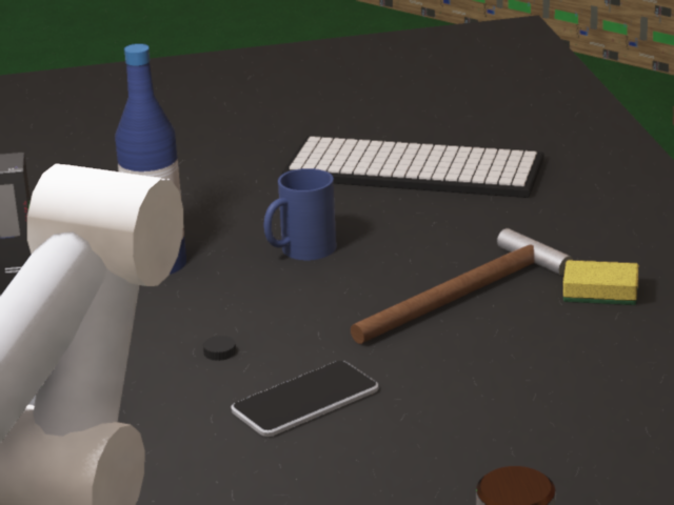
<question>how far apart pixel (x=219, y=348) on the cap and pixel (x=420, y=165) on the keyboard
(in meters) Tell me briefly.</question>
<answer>~0.56 m</answer>
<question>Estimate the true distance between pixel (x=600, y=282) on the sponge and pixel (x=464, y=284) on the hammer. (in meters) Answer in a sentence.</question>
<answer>That's roughly 0.17 m.</answer>
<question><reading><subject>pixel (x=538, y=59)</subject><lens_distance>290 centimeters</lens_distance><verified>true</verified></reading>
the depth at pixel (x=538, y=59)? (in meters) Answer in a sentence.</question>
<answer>That's 2.9 m.</answer>
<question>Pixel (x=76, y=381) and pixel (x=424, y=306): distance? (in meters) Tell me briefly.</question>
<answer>0.63 m</answer>
